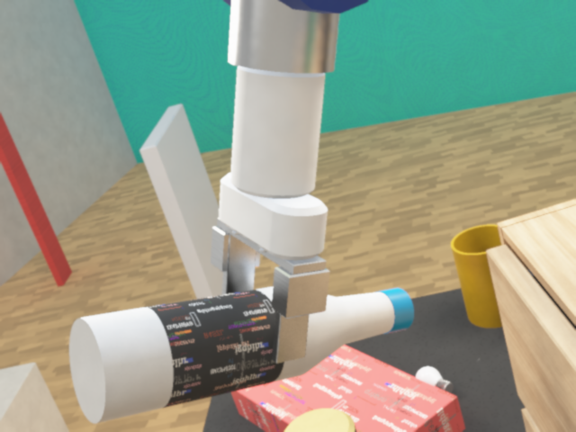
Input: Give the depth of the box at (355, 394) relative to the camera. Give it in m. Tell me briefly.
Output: 0.882 m, roughly.
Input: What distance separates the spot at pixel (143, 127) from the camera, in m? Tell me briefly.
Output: Roughly 4.851 m from the viewpoint.
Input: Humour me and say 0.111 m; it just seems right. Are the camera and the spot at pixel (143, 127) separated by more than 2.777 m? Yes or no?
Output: yes
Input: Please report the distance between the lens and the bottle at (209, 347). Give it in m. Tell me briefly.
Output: Estimated at 0.49 m.
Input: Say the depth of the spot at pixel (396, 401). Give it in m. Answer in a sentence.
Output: The depth is 0.851 m.
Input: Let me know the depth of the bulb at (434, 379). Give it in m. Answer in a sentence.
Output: It's roughly 0.899 m from the lens.
